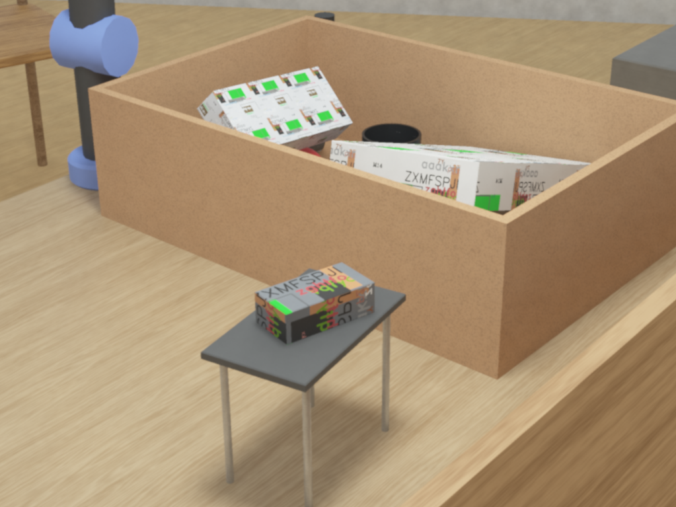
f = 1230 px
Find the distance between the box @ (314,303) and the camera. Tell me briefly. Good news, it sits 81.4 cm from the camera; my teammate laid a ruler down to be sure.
It's 81.4 cm away.
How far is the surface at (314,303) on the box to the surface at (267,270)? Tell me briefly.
I get 30.6 cm.
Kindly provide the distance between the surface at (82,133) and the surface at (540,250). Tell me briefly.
I get 56.2 cm.
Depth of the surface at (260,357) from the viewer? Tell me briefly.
That's 79.9 cm.
